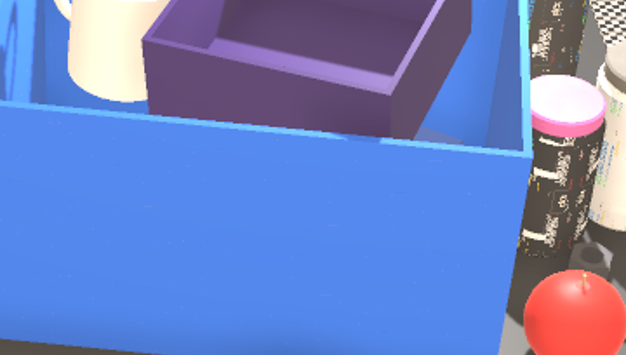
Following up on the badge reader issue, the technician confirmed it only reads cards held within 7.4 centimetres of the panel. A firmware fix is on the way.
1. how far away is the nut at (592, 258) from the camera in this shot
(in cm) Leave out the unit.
158
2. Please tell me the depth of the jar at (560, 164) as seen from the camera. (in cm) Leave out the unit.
152
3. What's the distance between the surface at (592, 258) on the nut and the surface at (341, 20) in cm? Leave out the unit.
29
